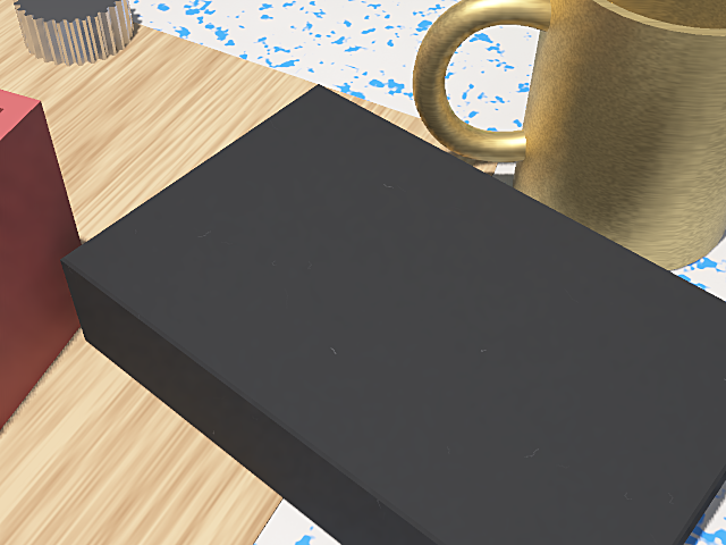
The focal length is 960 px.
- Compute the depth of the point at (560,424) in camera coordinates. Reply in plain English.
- About 22 cm.
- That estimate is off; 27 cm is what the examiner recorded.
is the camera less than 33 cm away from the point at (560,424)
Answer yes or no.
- yes
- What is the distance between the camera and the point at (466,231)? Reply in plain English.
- Depth: 32 cm.
